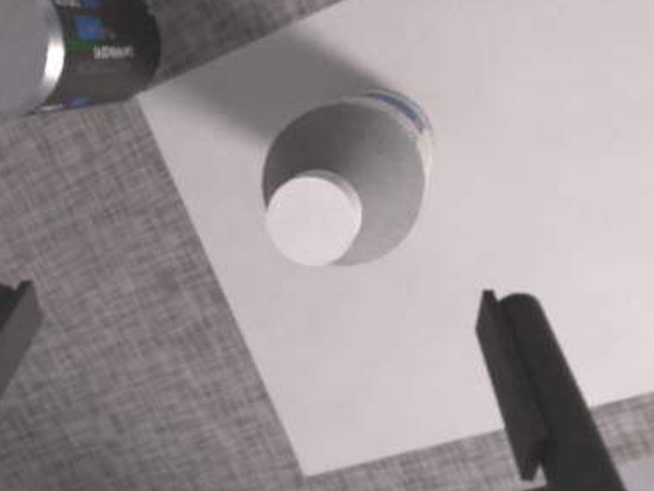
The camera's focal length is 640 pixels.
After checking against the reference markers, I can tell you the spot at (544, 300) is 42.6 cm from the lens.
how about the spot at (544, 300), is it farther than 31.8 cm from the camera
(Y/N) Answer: Y.
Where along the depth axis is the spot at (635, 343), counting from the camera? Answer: 42.2 cm.
